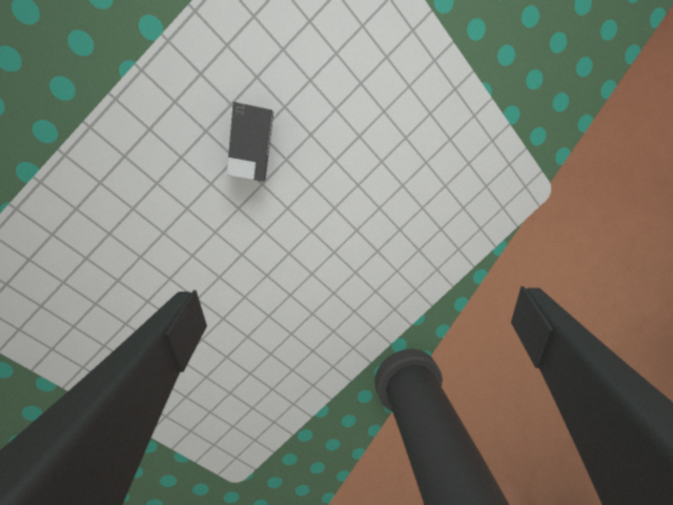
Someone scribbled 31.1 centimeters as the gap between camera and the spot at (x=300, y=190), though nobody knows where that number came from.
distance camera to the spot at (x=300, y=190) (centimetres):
39.3
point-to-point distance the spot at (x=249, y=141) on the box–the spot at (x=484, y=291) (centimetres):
139.7
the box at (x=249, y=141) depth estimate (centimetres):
34.6
